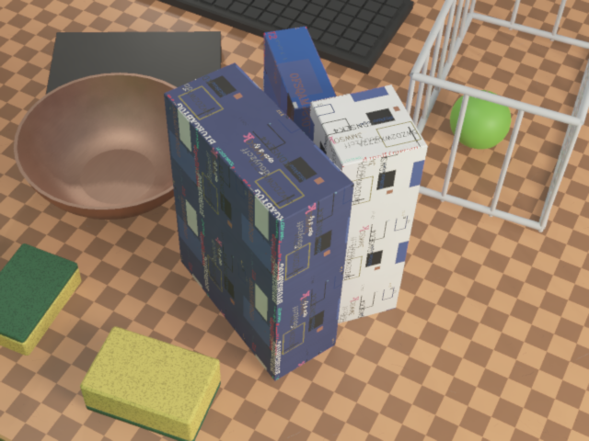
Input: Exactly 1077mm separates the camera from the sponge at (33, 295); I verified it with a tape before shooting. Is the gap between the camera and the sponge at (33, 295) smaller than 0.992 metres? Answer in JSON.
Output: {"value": false}
